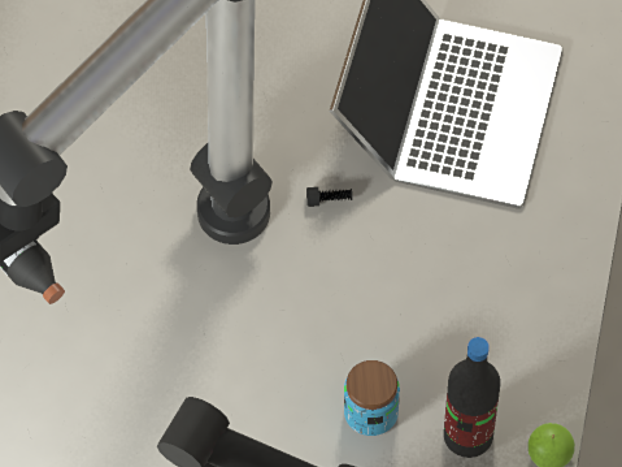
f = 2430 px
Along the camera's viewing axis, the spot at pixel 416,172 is 12.7ft out.
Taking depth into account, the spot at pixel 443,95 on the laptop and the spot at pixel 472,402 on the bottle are 2.2ft apart.
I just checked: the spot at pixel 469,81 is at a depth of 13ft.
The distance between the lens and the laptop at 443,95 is 13ft.
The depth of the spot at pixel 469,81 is 13ft.
